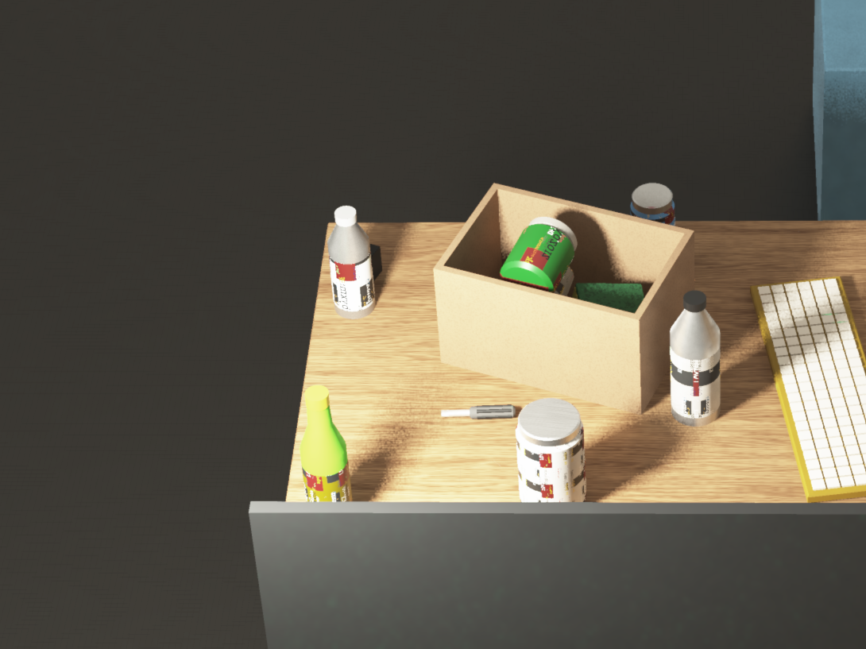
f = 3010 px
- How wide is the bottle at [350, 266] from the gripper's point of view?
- Around 0.06 m.
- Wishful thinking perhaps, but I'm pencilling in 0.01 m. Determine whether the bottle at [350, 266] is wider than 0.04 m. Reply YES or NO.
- YES.
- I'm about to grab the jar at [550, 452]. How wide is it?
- Around 0.09 m.
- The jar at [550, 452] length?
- Around 0.13 m.
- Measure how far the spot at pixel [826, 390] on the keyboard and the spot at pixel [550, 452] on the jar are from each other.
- Around 0.44 m.
